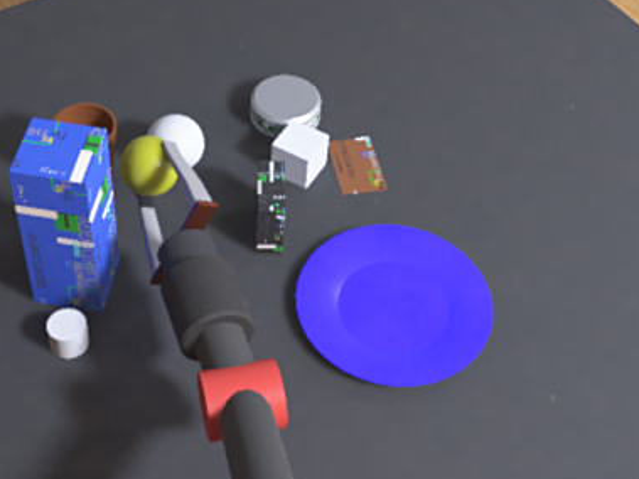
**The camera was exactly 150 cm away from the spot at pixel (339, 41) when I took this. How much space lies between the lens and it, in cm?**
150 cm

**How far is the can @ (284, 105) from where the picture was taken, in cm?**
136.6 cm

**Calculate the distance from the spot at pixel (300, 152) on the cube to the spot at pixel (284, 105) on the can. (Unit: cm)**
9.2 cm

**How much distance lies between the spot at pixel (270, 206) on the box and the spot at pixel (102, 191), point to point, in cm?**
19.2 cm

